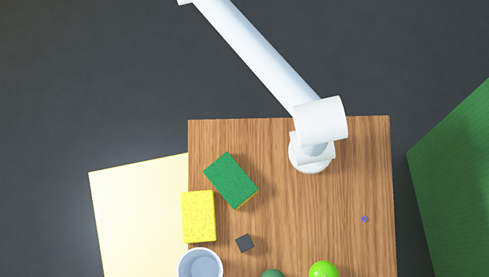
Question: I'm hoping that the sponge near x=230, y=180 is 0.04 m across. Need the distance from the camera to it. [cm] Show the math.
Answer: Actual size ≈ 6.7 cm
Edge pixels: (218, 191), (243, 170)
Size in pixels = √((243 - 218)² + (191 - 170)²) = 33 px
Focal length ≈ 710 px
Depth = focal length × actual size / size in pixels = 710 × 6.7 / 33 = 144.2 cm
